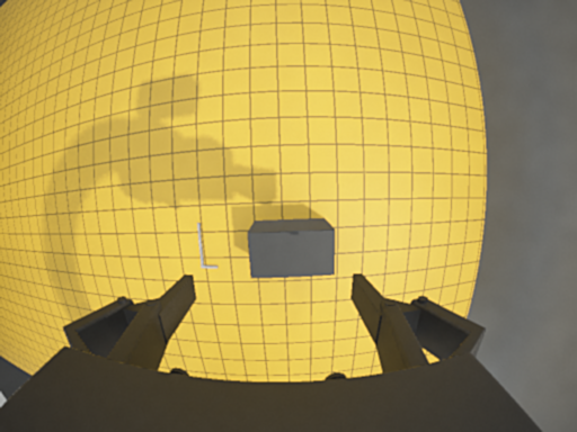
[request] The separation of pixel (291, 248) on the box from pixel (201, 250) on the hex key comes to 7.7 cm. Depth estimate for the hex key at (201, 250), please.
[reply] That's 18.3 cm.
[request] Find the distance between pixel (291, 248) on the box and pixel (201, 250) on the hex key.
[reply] The answer is 7.7 cm.
